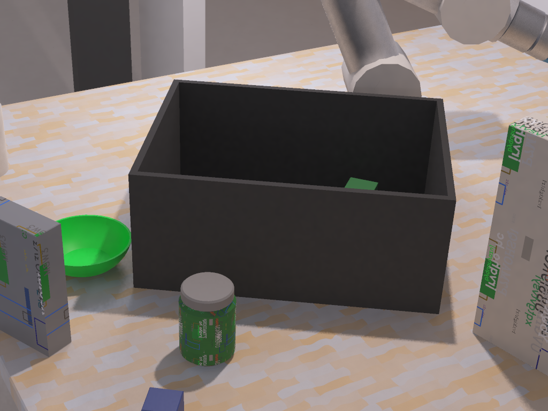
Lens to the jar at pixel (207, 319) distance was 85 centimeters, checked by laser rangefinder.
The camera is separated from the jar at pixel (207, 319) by 85 centimeters.
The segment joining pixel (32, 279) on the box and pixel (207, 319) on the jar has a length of 15.8 centimeters.
